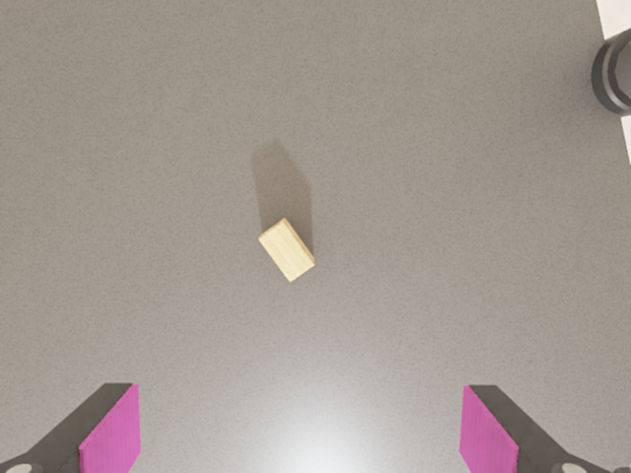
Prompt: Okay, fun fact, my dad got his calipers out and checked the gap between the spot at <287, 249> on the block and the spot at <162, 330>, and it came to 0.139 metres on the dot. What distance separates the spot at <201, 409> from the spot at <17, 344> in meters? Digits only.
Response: 0.17

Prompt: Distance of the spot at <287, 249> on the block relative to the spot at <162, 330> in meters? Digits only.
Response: 0.139

